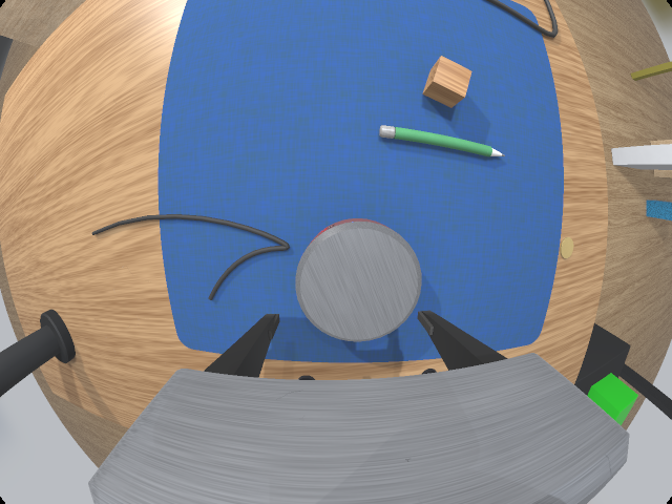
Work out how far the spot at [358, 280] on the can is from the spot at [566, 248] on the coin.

223 mm

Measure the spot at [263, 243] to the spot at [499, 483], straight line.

196 mm

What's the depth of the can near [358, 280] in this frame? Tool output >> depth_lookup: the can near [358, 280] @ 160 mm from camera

160 mm

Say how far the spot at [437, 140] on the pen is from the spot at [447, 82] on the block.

44 mm

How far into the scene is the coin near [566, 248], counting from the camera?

186 mm

